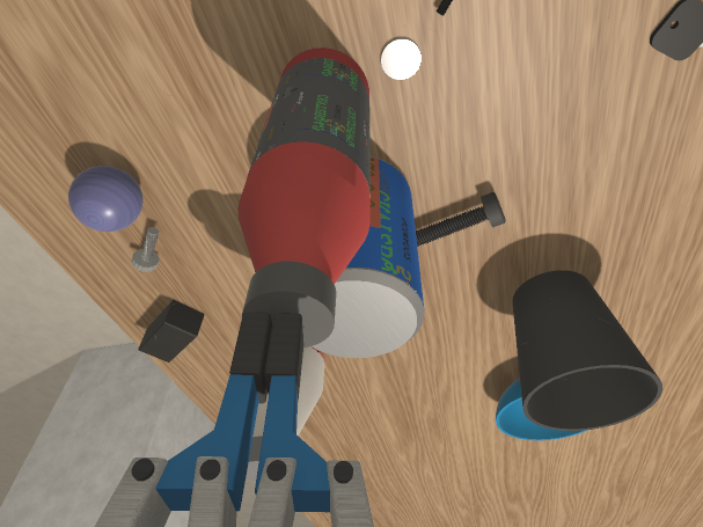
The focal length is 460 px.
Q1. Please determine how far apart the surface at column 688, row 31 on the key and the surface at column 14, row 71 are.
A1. 371 millimeters

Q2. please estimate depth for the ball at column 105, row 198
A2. 282 millimeters

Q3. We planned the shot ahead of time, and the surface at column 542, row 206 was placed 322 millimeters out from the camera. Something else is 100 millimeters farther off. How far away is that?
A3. 422 millimeters

